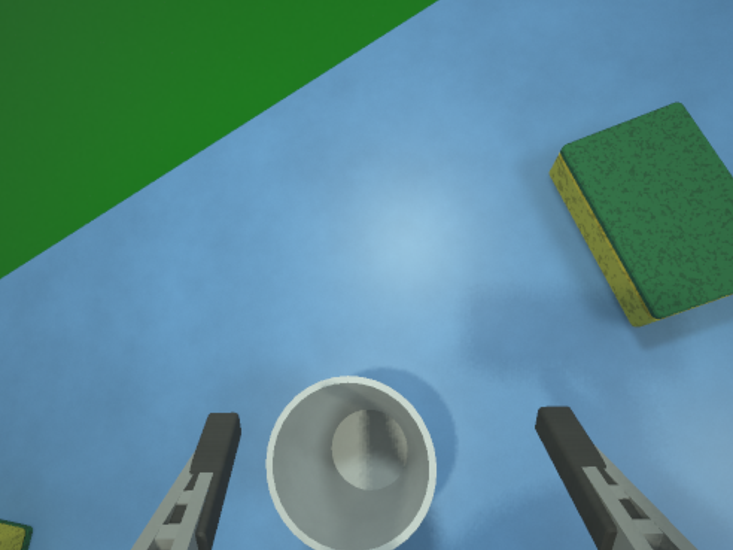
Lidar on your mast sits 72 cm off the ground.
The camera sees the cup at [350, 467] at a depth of 29 cm.
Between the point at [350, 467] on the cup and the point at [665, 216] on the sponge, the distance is 23 cm.
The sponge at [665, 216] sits 28 cm from the camera.
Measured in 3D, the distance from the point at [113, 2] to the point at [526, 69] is 166 cm.
